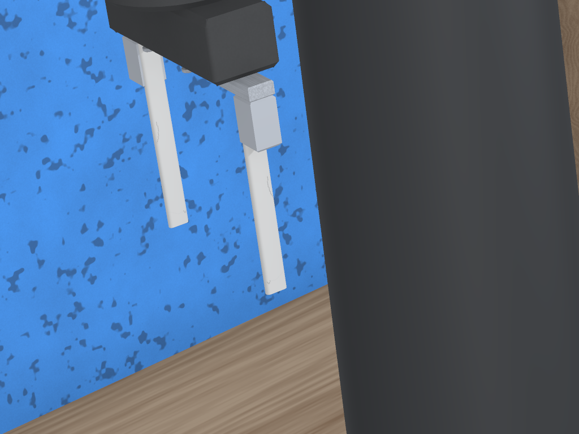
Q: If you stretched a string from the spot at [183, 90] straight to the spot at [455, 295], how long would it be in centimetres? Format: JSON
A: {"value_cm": 69.6}
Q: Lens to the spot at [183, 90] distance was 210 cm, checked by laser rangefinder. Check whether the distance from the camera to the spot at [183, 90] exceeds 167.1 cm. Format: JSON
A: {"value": true}
